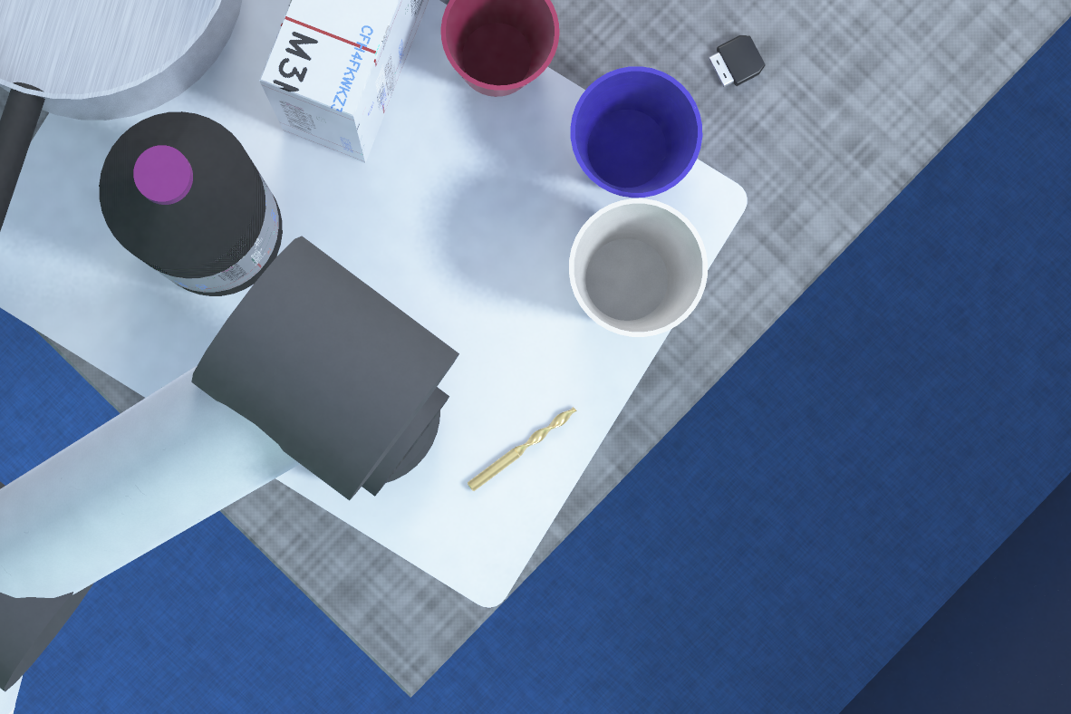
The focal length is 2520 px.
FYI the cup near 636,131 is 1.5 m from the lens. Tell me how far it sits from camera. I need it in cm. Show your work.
Depth ≈ 150.0 cm (your figure)
There's nothing to calculate: the depth is 150.0 cm.
